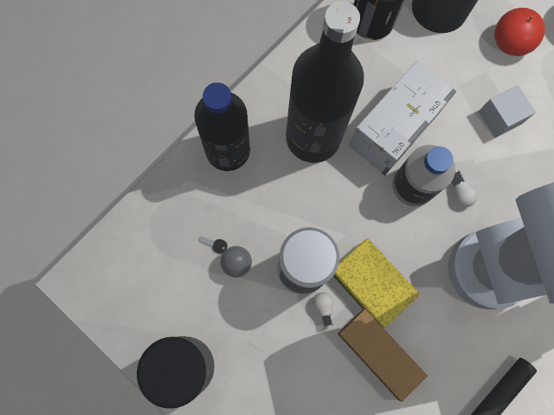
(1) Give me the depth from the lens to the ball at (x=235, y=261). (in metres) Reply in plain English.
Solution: Close to 0.705m.
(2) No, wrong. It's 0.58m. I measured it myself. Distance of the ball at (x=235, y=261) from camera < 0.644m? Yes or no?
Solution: Yes.
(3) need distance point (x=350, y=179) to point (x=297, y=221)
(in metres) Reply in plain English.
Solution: It comes to 0.076m.
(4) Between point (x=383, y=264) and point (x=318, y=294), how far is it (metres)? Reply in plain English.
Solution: I get 0.074m.
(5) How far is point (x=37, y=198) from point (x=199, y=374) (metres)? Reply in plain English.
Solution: 0.79m
